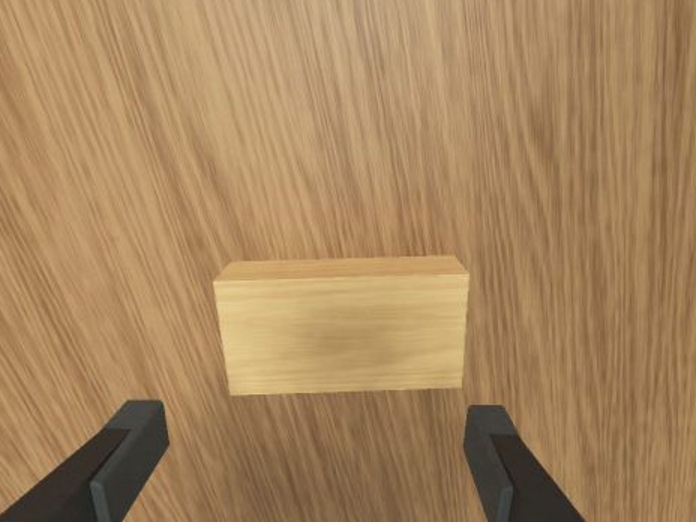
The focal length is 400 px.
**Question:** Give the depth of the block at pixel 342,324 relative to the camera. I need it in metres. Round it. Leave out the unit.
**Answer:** 0.18

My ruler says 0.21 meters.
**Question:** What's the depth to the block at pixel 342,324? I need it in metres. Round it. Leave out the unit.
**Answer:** 0.21

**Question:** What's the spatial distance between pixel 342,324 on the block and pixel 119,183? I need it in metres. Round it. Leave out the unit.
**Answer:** 0.14

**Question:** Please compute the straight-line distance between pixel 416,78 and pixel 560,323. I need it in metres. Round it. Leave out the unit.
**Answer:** 0.17

